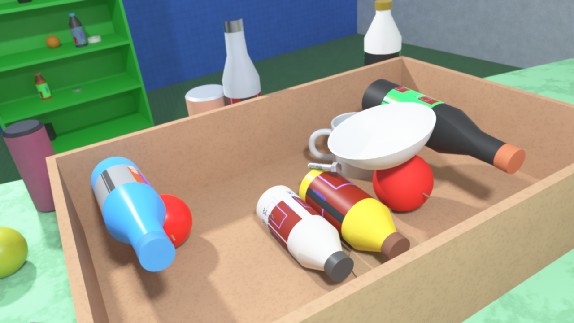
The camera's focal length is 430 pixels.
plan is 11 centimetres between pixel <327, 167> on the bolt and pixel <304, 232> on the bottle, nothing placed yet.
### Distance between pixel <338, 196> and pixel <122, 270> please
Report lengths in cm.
27.7 centimetres

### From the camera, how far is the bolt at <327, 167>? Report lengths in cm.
54.7 centimetres

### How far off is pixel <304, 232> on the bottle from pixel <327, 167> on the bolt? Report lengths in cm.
10.3 centimetres

